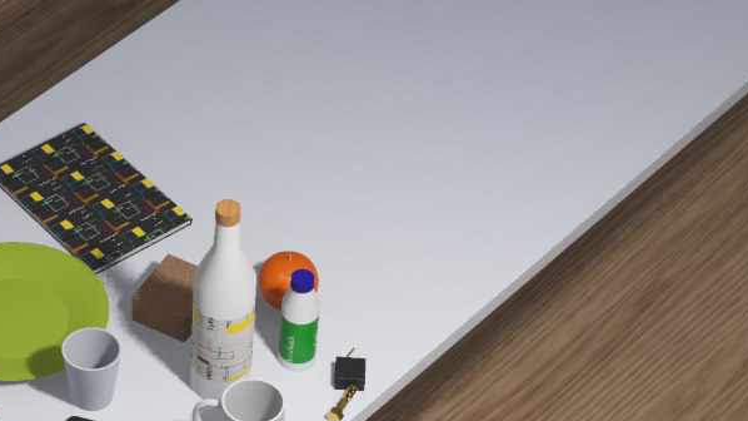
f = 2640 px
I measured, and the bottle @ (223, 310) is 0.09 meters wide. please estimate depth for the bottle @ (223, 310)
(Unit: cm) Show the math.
True size ≈ 9.0 cm (from the question)
Edge pixels: (193, 298), (254, 301)
Size in the image = sqrt((254 - 193)^2 + (301 - 298)^2) = 61 px
Depth = focal length * true size / size in the image = 2640 * 9.0 / 61 = 389.5 cm
